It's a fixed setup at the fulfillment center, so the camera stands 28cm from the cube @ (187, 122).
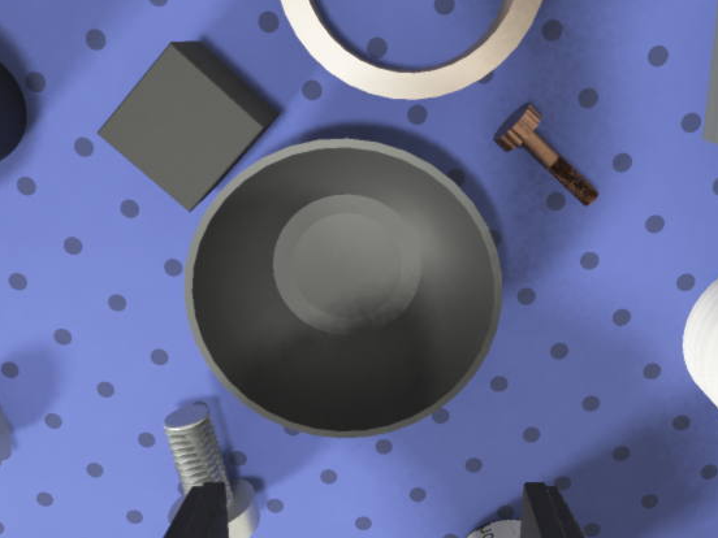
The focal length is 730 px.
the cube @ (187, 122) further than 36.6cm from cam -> Nope.
